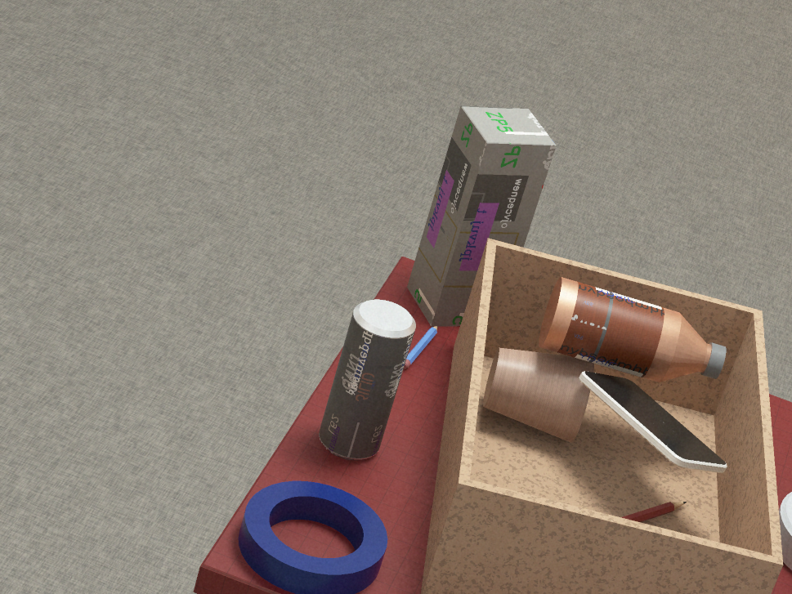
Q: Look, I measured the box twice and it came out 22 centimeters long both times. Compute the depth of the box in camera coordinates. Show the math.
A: Actual size ≈ 22.0 cm (your figure)
Edges: (448, 326), (513, 108)
Size in pixels = √((513 − 448)² + (326 − 108)²) = 227 px
Focal length ≈ 2330 px
Distance = focal length × actual size ÷ size in pixels = 2330 × 22.0 ÷ 227 = 225.8 cm
